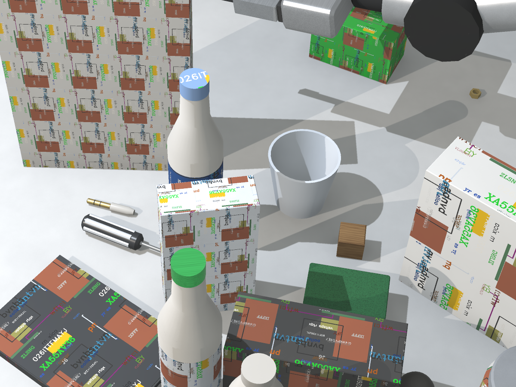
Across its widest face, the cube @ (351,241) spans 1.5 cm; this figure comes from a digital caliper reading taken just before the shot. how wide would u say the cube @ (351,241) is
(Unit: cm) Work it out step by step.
Real size ≈ 1.5 cm (as stated)
Answer: 1.5 cm
